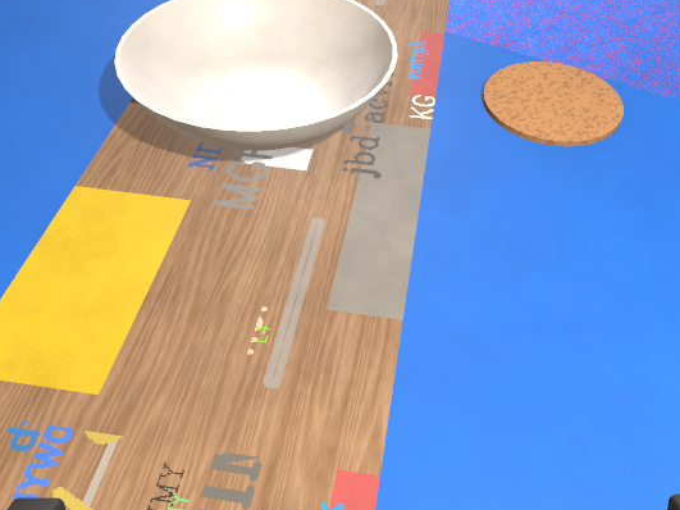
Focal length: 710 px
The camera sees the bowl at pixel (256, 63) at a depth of 505 mm.
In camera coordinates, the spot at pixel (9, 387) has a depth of 327 mm.
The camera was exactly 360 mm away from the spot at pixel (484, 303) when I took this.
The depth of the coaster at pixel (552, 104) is 474 mm.
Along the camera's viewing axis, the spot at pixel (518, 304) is 359 mm out.
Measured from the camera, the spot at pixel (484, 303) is 360 mm away.
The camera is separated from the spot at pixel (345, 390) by 323 mm.
